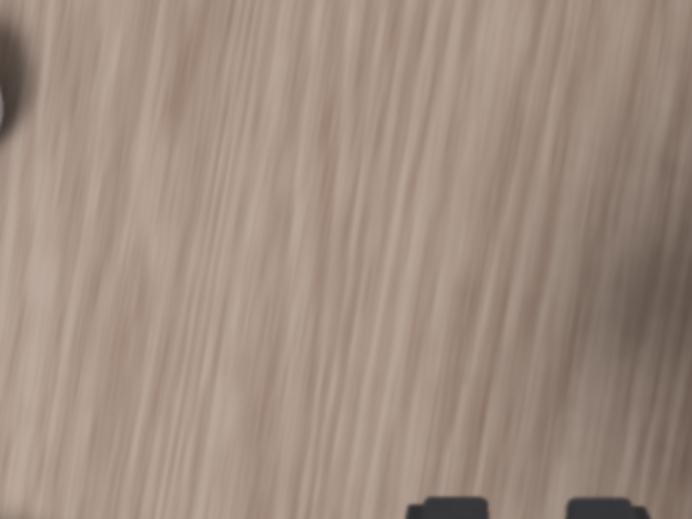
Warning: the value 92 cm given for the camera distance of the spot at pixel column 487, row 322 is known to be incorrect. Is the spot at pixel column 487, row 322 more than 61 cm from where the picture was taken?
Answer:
no
